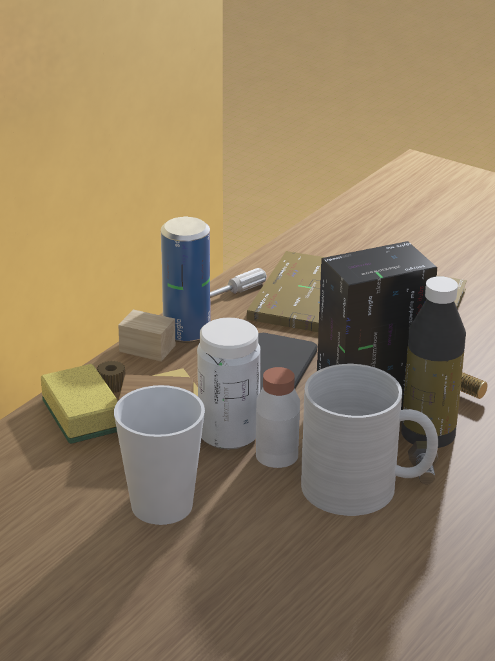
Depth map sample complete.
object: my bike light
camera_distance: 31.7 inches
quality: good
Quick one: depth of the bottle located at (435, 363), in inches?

Roughly 53.5 inches

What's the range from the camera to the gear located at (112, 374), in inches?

Roughly 58.3 inches

